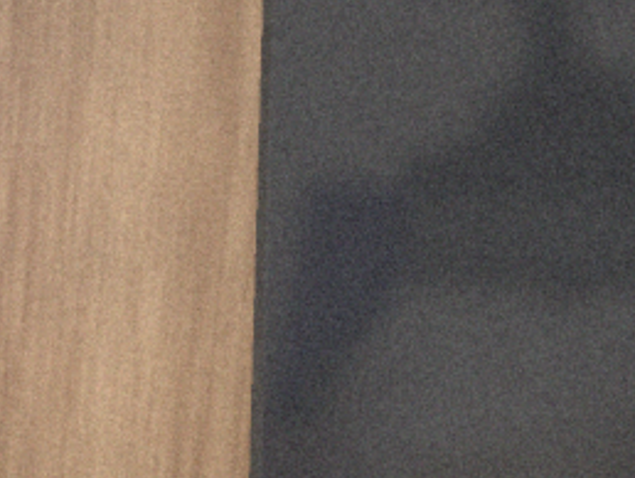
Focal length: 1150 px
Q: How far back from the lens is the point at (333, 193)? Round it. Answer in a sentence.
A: The camera is 5 in from the point at (333, 193).
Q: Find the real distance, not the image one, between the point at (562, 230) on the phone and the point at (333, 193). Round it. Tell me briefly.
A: About 1 in.
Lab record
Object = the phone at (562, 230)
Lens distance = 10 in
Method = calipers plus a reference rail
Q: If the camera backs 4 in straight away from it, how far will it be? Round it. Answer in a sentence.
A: That would be 14 in.
